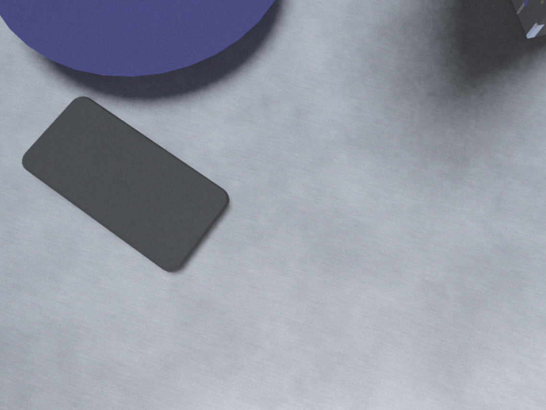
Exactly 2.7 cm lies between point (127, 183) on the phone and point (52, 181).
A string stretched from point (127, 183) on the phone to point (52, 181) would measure 2.7 cm.
